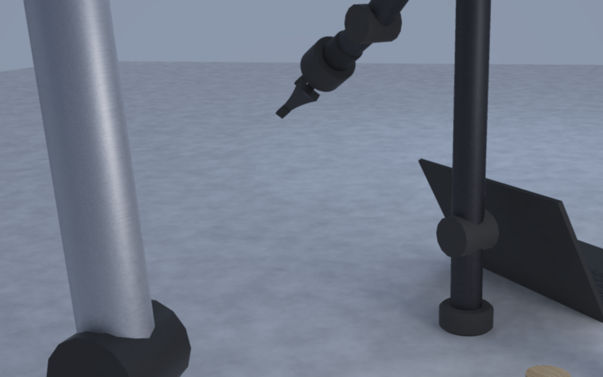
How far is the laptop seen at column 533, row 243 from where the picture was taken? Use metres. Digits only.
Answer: 1.26
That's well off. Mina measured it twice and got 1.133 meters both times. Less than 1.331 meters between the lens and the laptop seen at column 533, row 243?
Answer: yes
